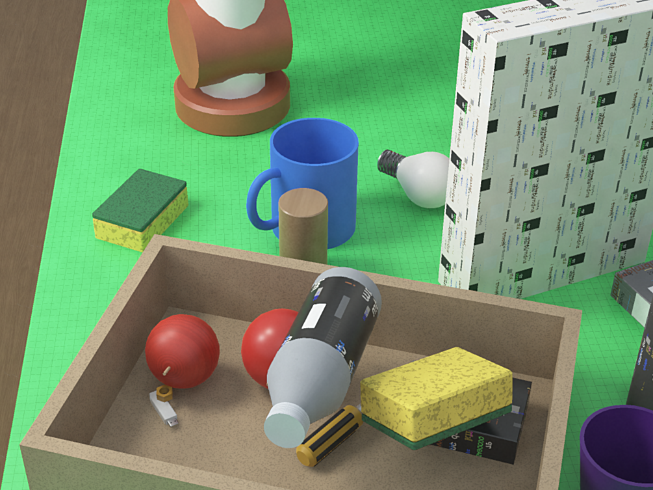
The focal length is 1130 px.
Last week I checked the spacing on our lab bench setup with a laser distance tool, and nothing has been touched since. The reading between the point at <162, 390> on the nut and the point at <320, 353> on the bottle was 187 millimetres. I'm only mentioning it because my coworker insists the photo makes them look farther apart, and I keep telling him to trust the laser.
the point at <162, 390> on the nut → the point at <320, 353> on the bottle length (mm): 187
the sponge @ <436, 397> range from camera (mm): 828
